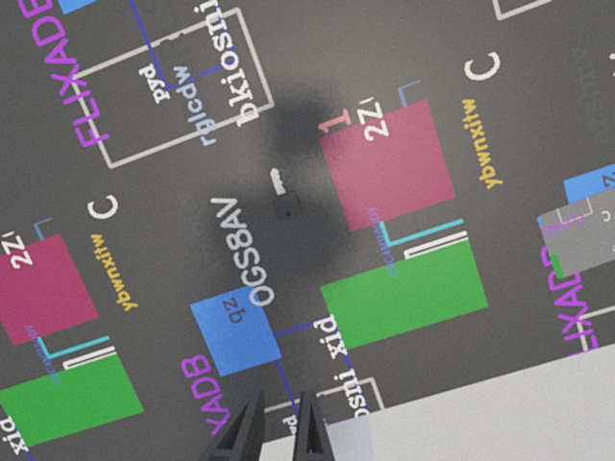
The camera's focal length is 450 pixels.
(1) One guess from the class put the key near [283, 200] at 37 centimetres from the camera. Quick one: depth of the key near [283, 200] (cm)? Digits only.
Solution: 34.2
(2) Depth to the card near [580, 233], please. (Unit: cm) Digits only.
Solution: 33.9
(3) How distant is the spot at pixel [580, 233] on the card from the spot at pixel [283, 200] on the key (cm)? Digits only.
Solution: 22.7
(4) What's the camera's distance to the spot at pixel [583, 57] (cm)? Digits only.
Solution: 31.4
